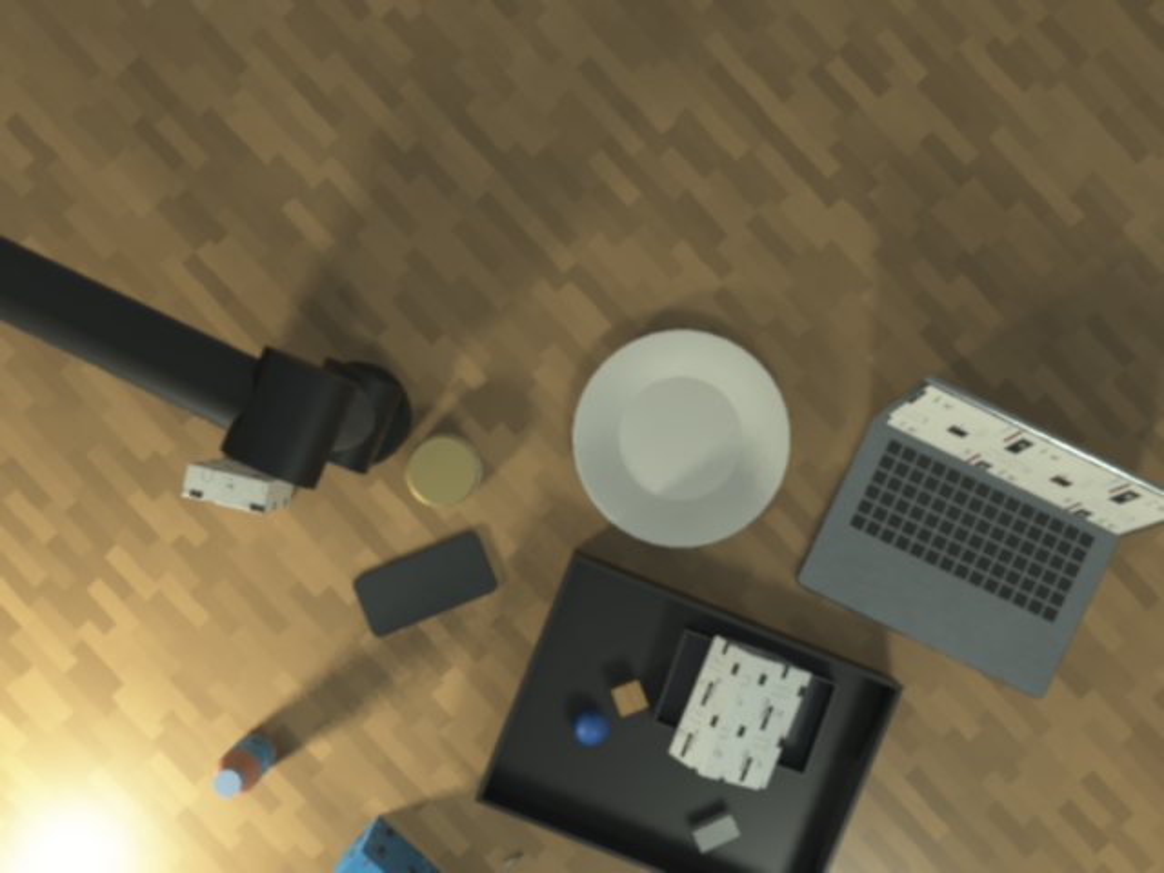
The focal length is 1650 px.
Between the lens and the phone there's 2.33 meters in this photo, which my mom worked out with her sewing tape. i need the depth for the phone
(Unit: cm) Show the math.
Depth = 233.0 cm, as given
So the depth is 233.0 cm.
